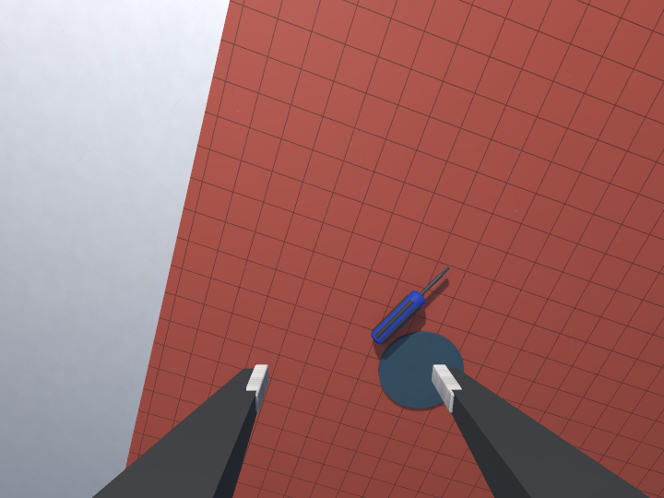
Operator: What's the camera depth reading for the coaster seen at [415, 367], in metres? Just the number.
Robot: 0.305
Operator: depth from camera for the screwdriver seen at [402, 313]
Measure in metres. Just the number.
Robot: 0.276
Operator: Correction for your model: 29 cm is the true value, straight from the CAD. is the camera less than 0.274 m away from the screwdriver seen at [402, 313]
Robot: No.
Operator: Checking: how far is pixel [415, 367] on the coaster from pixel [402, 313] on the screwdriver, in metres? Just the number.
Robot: 0.083
